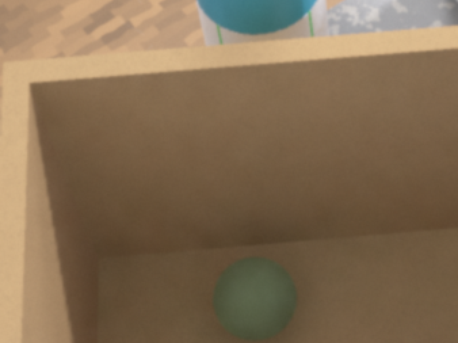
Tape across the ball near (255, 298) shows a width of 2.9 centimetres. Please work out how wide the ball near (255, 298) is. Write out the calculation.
Physical size ≈ 2.9 cm (from the question)
No estimate is needed, so the answer is 2.9 cm.
